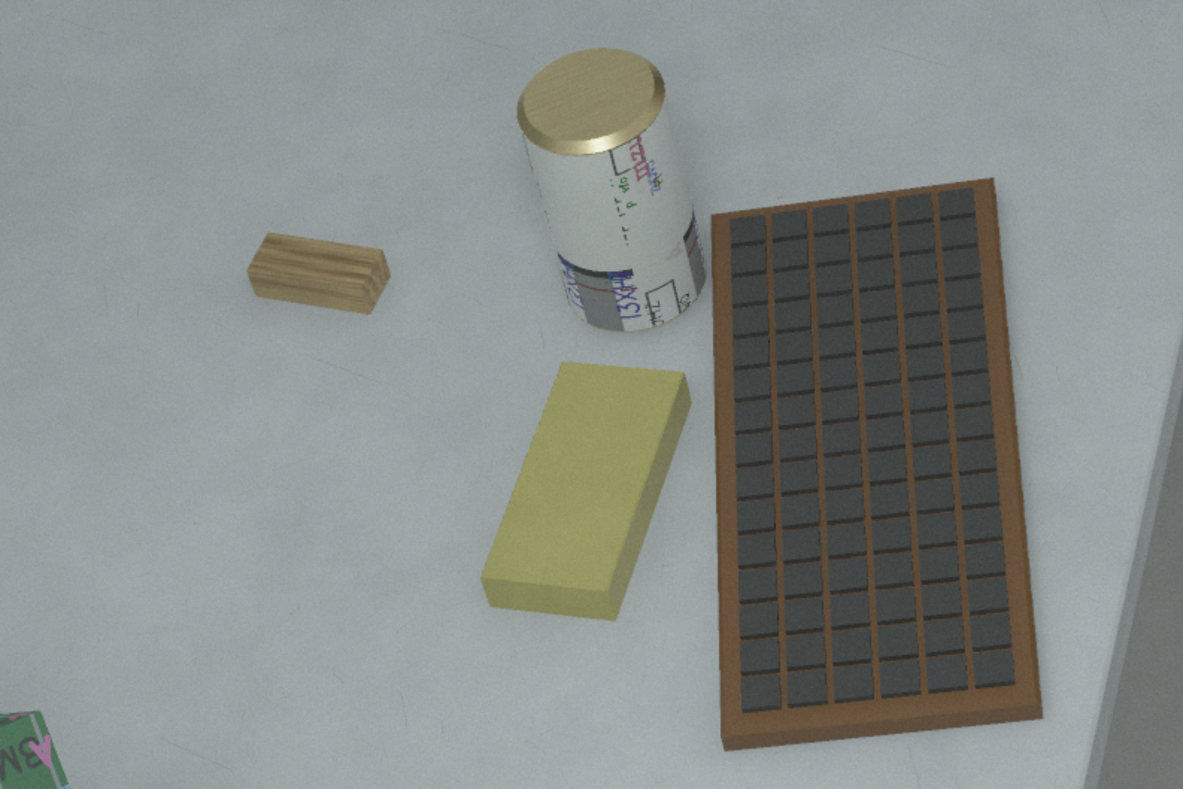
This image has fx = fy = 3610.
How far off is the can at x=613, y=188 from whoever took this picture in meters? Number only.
1.57
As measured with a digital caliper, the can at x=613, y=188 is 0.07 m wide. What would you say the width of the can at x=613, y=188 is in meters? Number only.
0.07
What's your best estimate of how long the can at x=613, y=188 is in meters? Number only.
0.14
